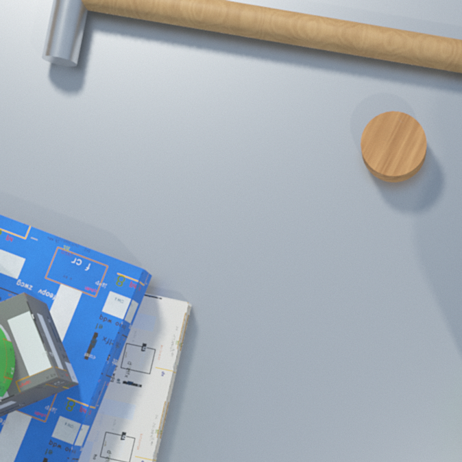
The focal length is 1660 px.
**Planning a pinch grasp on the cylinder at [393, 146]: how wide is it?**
0.05 meters

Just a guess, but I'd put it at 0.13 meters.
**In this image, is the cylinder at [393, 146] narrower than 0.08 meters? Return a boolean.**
true

